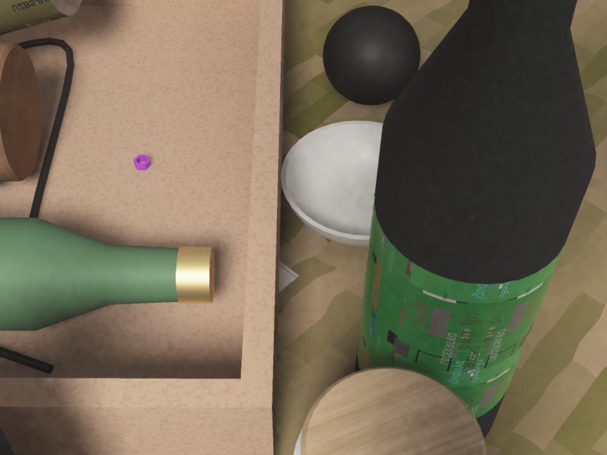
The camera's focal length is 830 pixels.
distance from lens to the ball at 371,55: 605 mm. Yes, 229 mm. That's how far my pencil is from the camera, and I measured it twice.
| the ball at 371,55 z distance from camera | 605 mm |
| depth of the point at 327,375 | 503 mm |
